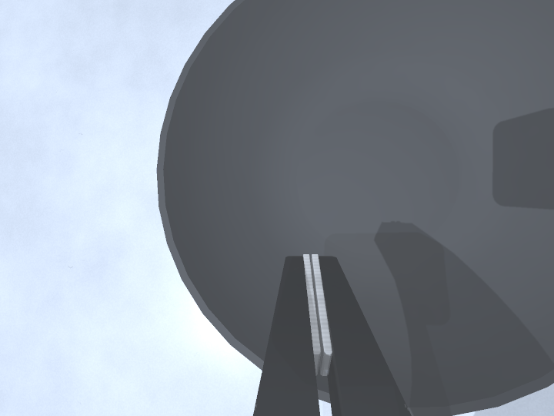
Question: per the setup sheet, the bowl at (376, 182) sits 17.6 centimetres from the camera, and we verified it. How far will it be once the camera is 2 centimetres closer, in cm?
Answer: Going by the figure you gave, it's 15.6 centimetres.

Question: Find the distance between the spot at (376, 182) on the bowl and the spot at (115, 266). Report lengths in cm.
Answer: 15.8 centimetres

